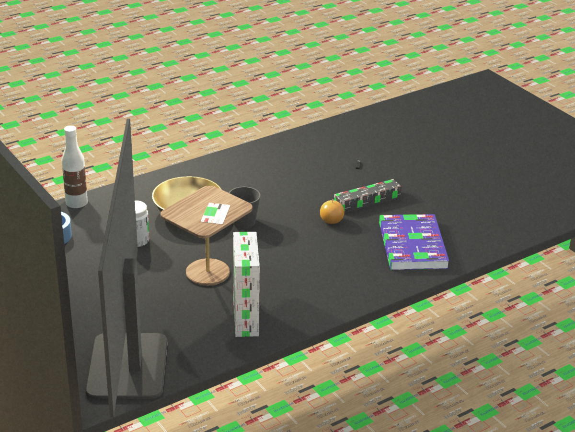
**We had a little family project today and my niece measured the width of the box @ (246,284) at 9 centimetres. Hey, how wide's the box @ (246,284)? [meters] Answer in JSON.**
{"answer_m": 0.09}

